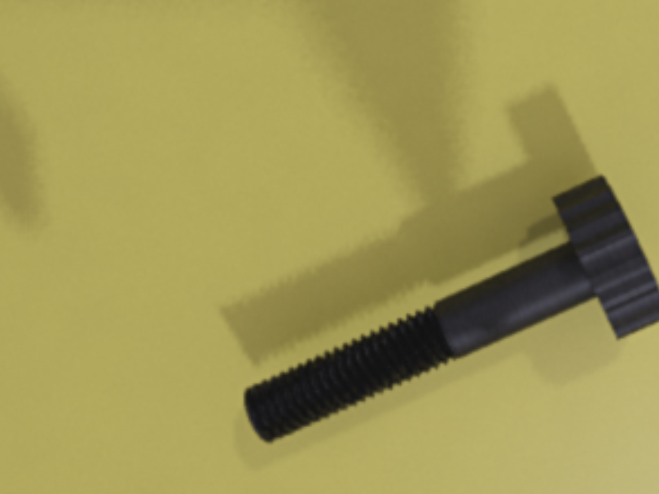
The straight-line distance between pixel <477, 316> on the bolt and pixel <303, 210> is 3.5 cm.
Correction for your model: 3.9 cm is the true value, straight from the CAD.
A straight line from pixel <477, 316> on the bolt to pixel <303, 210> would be 3.9 cm long.
